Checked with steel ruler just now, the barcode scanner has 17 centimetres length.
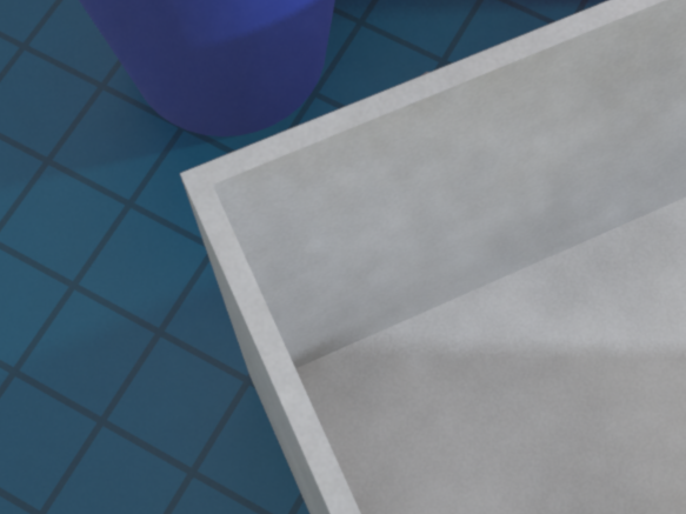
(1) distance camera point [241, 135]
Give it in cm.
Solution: Approximately 33.6 centimetres.
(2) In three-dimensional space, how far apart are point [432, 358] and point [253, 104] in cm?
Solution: They're about 8.1 centimetres apart.
